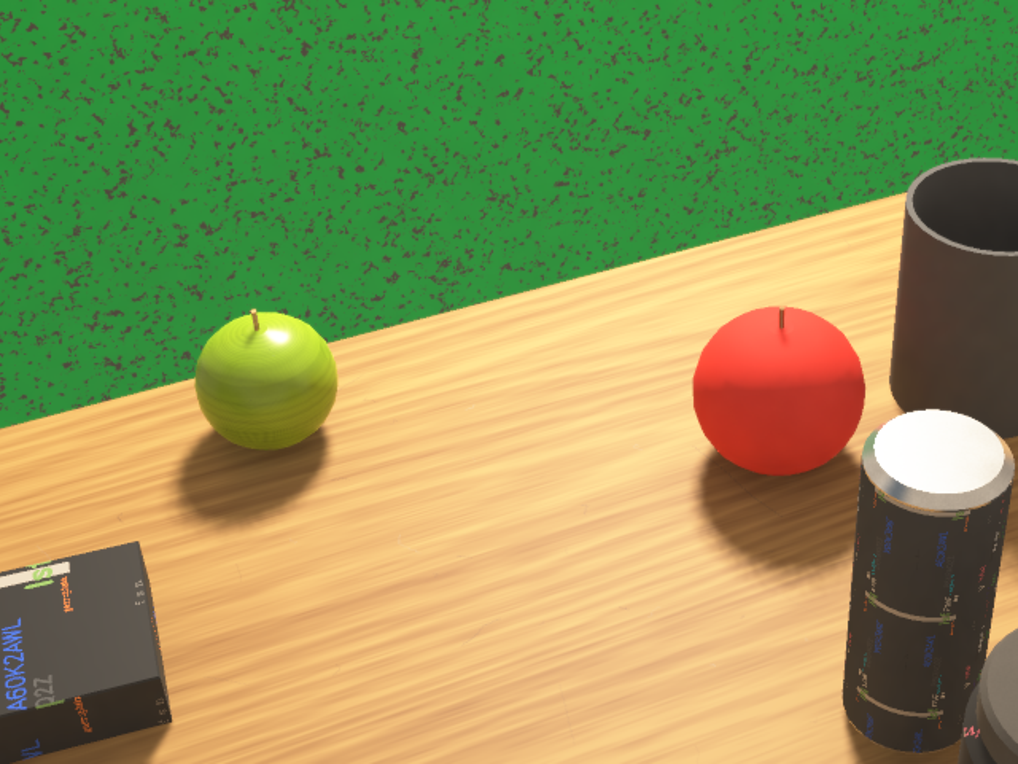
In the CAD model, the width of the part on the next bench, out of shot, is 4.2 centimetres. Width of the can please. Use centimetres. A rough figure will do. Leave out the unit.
5
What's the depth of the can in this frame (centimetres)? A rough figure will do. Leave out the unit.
61
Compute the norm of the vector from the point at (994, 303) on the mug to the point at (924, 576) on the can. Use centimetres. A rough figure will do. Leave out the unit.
20
